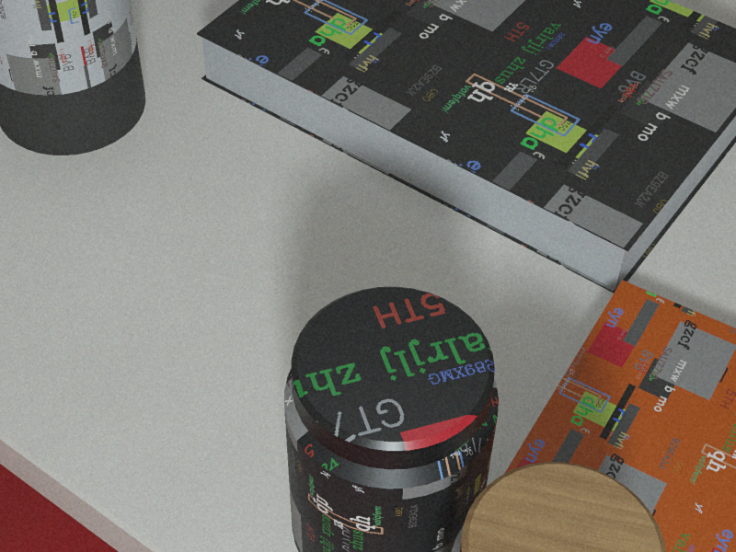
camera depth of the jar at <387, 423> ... 0.412 metres
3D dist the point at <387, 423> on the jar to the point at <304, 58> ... 0.285 metres
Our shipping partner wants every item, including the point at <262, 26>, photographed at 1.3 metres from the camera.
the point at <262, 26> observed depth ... 0.664 metres
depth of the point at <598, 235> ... 0.573 metres
